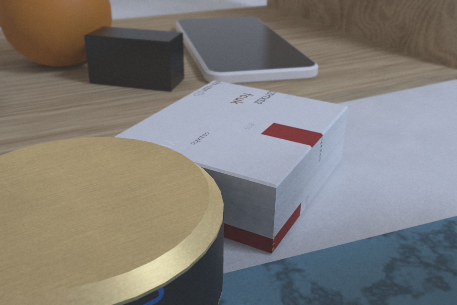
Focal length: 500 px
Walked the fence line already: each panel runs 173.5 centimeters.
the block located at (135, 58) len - 5.8 centimeters.
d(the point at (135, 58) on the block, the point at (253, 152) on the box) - 14 centimeters.
